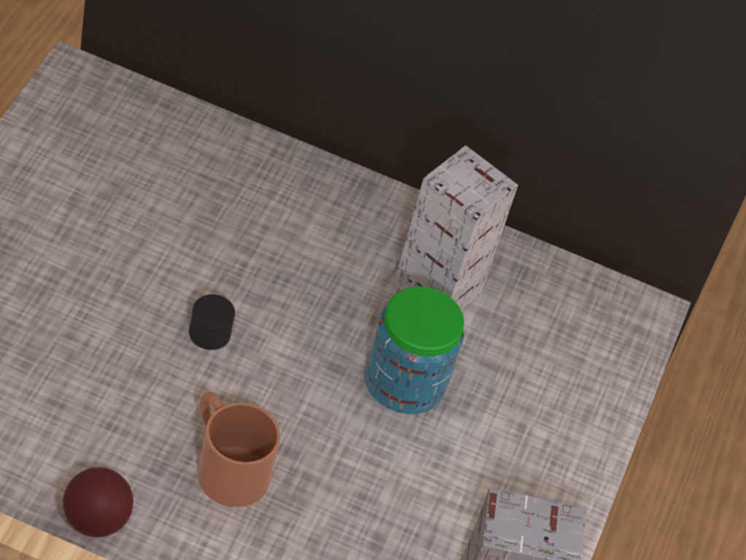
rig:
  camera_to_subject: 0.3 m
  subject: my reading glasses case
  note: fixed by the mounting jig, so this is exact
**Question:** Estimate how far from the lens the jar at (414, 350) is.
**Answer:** ~2.1 m

